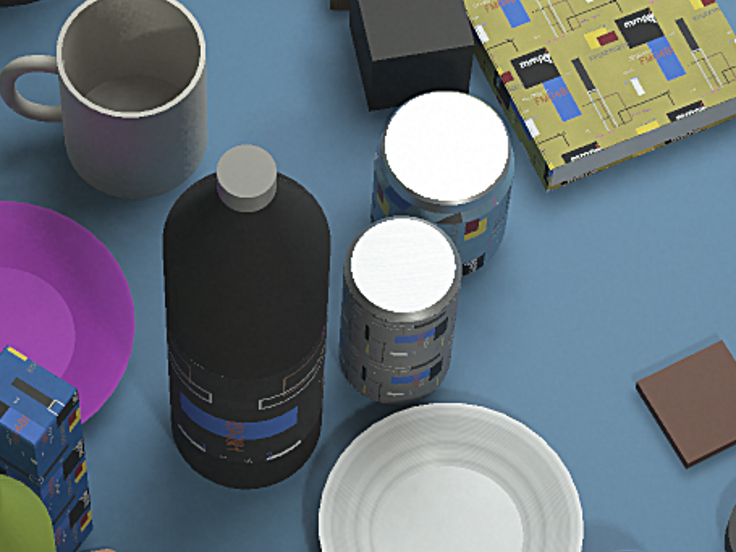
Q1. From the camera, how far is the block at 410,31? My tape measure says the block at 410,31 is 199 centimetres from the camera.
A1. 199 centimetres.

